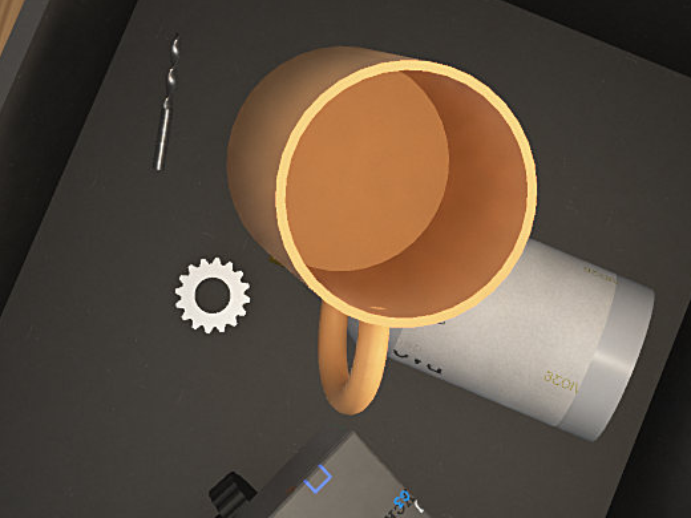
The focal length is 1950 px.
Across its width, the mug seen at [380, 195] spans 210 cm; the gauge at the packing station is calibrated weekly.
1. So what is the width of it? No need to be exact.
210 cm can't be right. It looks like about 9 cm.
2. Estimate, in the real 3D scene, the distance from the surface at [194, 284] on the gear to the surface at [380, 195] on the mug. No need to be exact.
They're about 10 cm apart.
